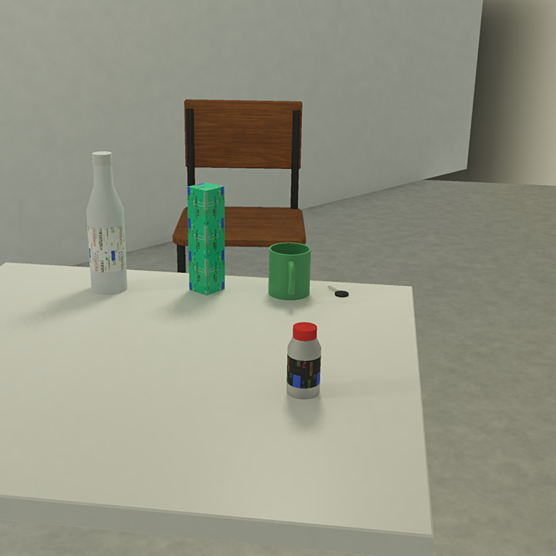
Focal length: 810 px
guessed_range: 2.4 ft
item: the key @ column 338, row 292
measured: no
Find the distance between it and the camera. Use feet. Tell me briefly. Looks like 4.5 ft.
